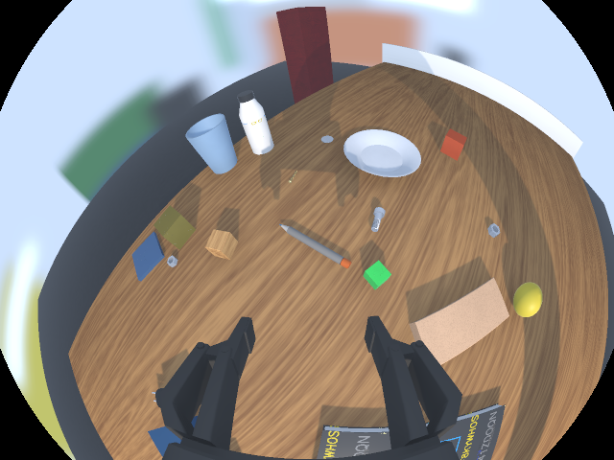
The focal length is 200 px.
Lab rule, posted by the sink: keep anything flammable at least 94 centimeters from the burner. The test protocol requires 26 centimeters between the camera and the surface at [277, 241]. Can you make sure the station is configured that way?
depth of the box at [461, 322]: 16.8 centimeters.
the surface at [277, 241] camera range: 28.2 centimeters.
